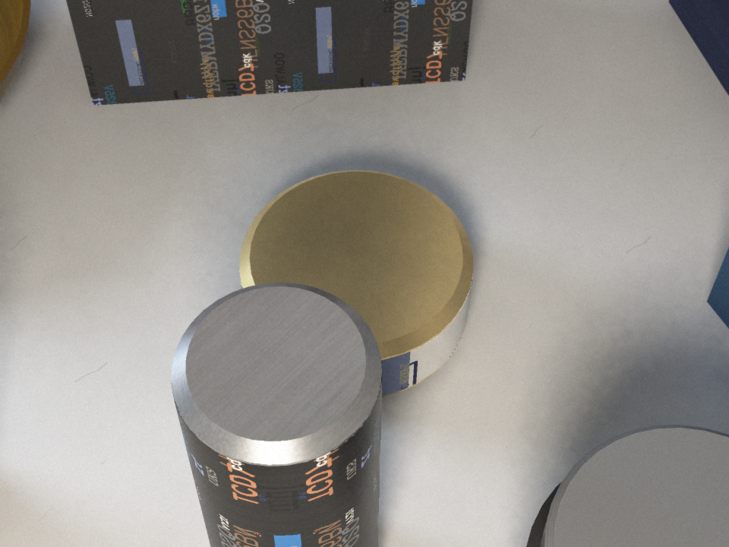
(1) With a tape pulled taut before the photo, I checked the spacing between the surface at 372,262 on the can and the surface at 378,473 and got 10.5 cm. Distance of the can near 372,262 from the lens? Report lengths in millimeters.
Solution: Around 416mm
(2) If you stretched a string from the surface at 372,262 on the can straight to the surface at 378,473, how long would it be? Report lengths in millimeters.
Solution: 105mm
